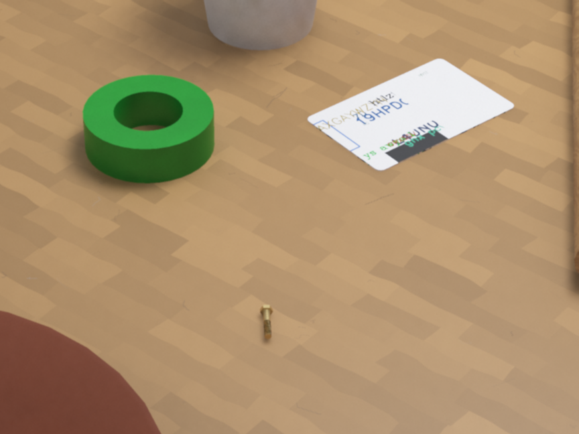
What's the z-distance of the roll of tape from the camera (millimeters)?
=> 811 mm
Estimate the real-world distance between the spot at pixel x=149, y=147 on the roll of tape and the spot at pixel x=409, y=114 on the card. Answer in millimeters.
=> 133 mm
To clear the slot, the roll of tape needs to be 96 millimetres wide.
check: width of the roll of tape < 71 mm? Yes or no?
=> yes
